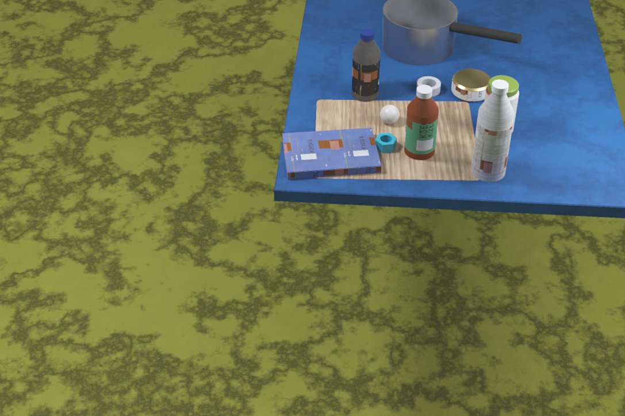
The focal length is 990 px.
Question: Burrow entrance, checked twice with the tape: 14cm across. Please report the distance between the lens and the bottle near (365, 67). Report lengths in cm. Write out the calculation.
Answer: Actual size ≈ 5.7 cm
Endpoints: (353, 64), (380, 65)
Size in the image = √((380 − 353)² + (65 − 64)²) = 27 px
Depth = focal length × actual size / size in the image = 990 × 5.7 / 27 = 209.0 cm
